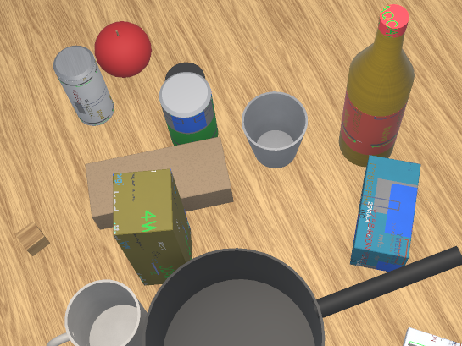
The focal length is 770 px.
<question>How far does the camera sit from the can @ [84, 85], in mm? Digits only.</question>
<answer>984</answer>
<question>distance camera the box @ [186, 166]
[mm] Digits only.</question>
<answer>1001</answer>
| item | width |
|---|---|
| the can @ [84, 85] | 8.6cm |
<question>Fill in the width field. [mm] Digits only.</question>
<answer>86</answer>
